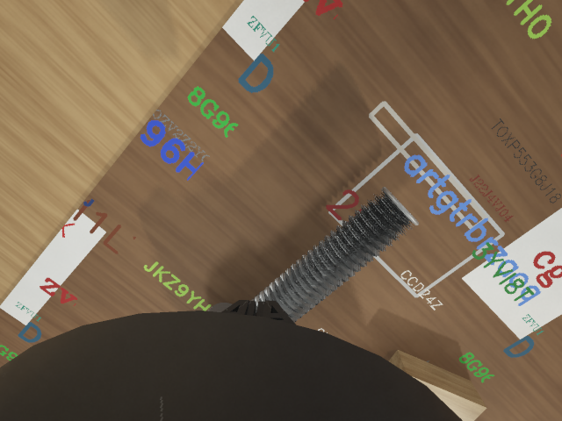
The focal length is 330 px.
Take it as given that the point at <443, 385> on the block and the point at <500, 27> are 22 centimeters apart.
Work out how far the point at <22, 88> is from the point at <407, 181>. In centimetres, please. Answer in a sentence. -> I get 23.2 cm.
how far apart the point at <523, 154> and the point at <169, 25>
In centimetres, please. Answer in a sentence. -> I get 20.9 cm.
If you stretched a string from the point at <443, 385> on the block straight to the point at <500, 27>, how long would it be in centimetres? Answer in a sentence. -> I get 22 cm.
